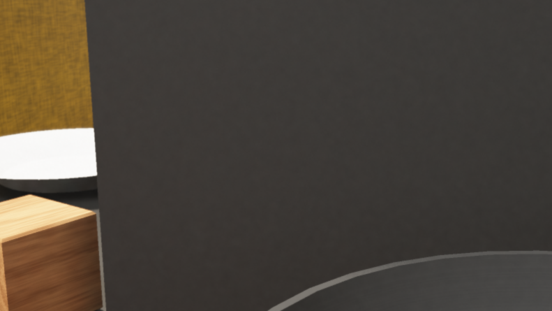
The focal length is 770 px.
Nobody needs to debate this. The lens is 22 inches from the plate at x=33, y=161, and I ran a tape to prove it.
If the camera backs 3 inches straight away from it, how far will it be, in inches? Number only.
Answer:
25
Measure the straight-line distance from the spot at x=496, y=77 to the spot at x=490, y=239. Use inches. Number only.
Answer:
2.3
